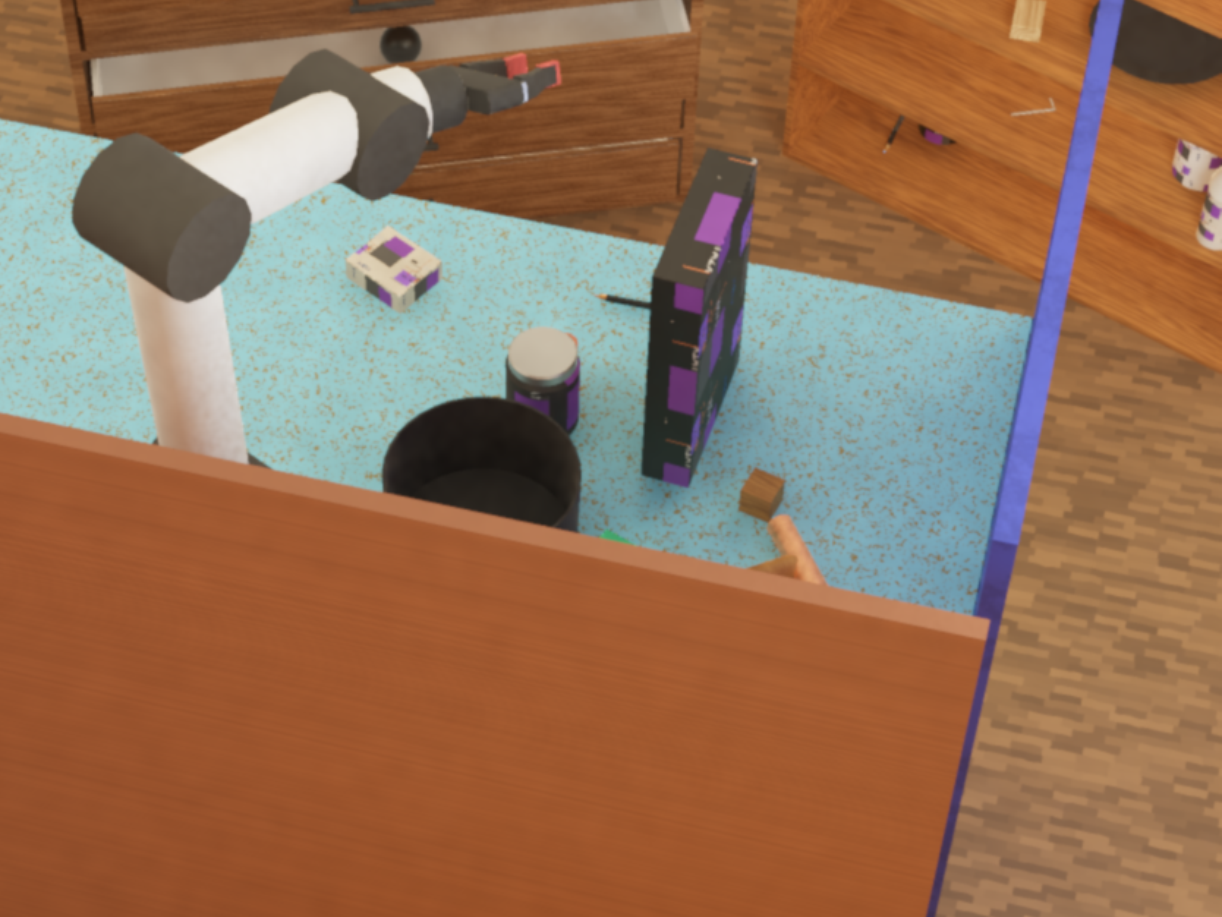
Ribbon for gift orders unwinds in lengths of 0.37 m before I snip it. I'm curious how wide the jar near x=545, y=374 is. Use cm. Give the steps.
Distance from the camera ≈ 302.0 cm
Endpoints: (506, 380), (579, 380)
Size in pixels = 579 - 506 = 73 px
Focal length ≈ 2920 px
Physical size = distance from the camera × size in pixels / focal length = 302.0 × 73 / 2920 = 7.5 cm
